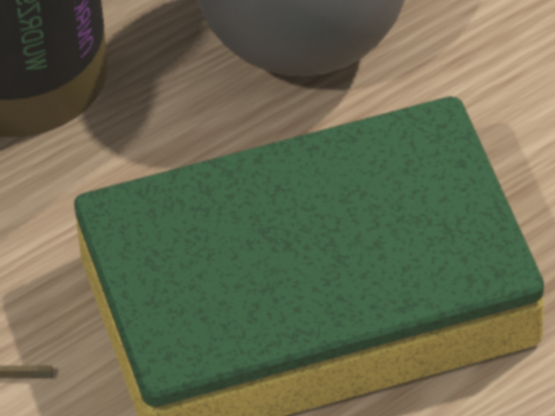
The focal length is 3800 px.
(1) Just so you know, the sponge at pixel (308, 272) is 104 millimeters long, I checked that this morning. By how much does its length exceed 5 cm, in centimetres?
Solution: 5.4 cm
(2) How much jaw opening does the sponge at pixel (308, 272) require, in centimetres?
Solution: 6.9 cm
